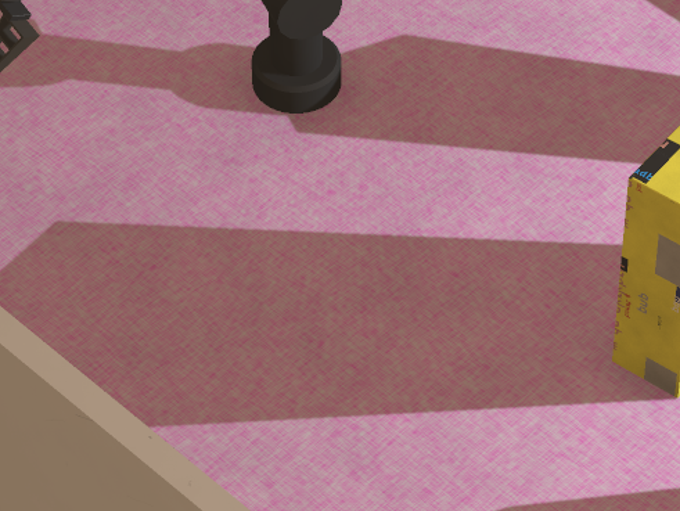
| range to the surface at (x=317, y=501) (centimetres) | 262 |
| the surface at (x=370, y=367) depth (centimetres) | 271 |
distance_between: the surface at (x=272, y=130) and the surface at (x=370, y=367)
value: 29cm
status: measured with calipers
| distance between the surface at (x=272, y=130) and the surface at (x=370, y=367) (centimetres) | 29 |
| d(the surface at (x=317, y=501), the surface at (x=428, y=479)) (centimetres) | 9 |
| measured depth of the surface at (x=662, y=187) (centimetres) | 252 |
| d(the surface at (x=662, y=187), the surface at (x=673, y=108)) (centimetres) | 39 |
